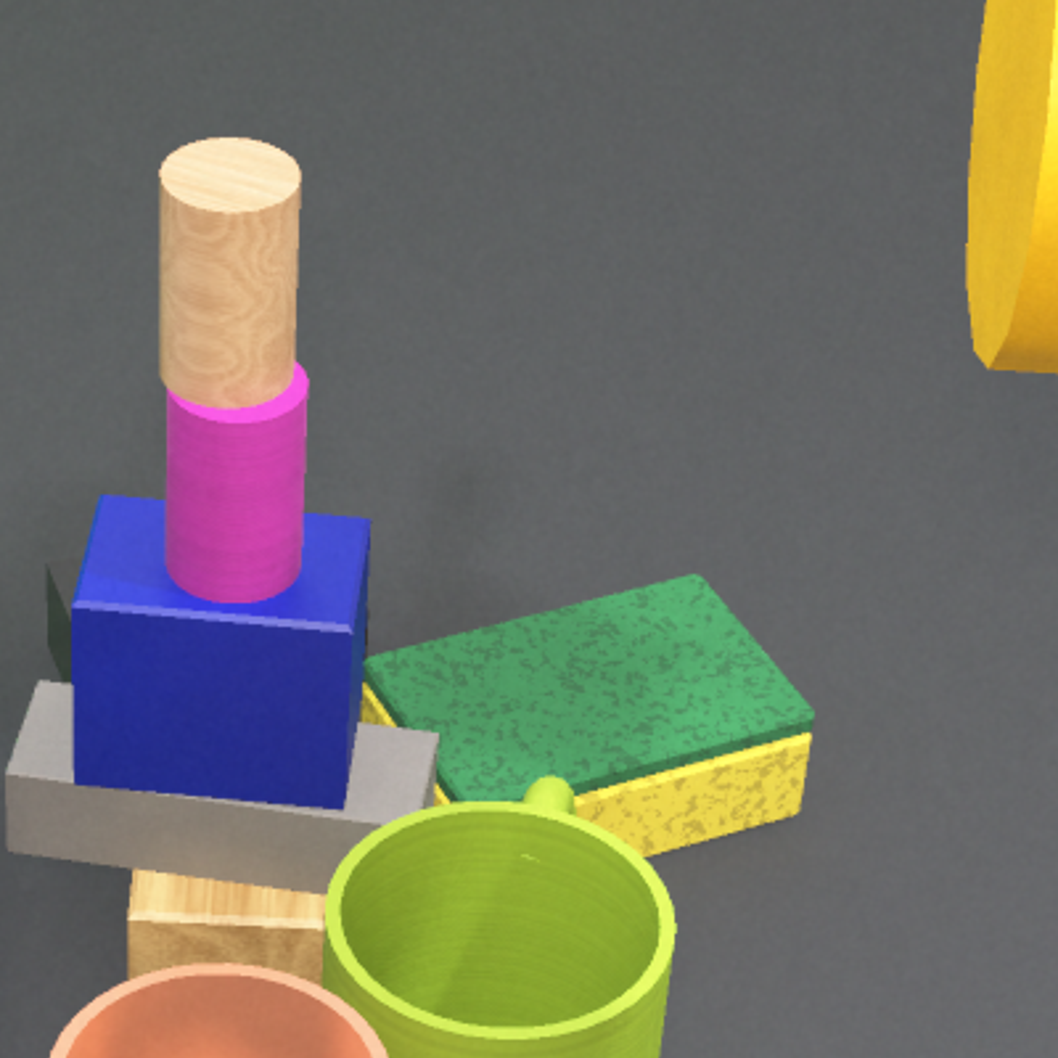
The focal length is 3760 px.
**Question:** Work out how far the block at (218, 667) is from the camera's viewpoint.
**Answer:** 79.6 cm.

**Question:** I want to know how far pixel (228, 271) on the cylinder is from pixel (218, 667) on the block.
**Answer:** 9.4 cm.

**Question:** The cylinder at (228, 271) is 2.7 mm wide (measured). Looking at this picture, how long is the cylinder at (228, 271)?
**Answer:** 5.3 cm.

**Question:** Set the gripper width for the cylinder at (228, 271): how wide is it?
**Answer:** Roughly 2.7 cm. The 2.7 mm figure must have the wrong number or unit.

